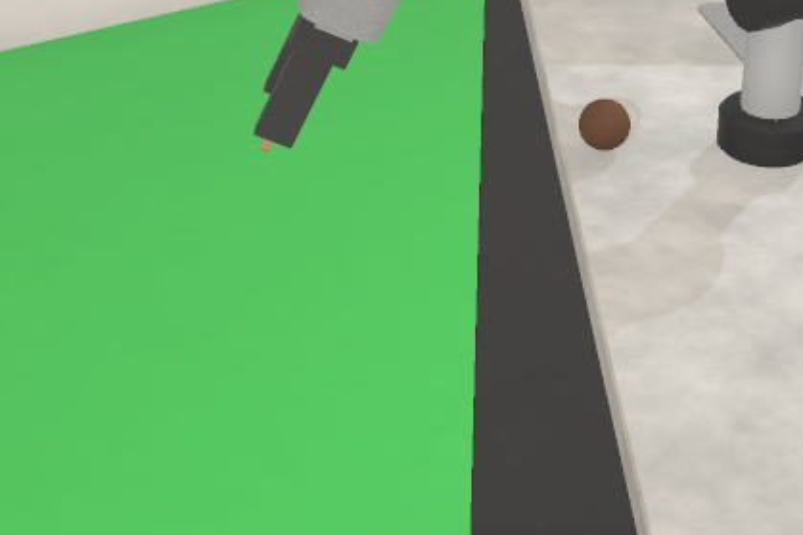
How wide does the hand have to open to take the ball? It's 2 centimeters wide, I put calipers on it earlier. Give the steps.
Physical span = 2.0 cm (your figure)
No estimate is needed, so the answer is 2.0 cm.
